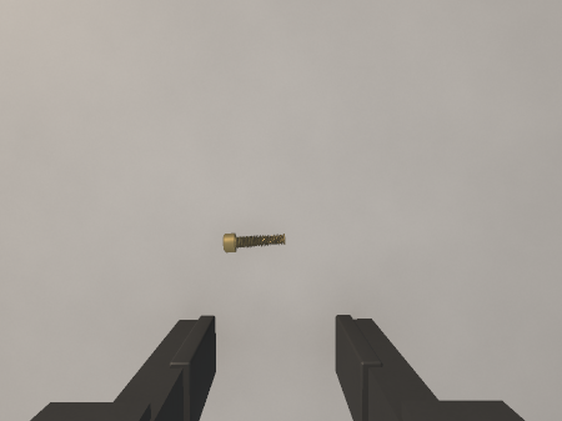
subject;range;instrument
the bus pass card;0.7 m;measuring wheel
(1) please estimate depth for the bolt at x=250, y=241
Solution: Approximately 0.119 m.
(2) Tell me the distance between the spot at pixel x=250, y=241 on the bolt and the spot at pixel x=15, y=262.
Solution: Approximately 0.1 m.
